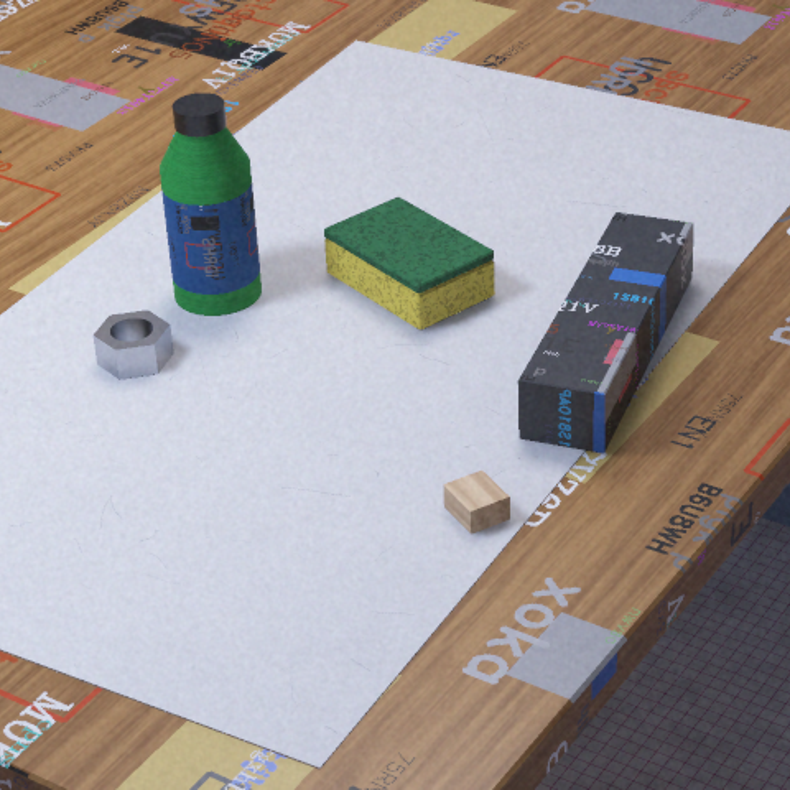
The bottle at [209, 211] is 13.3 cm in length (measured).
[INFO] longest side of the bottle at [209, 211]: 13.3 cm
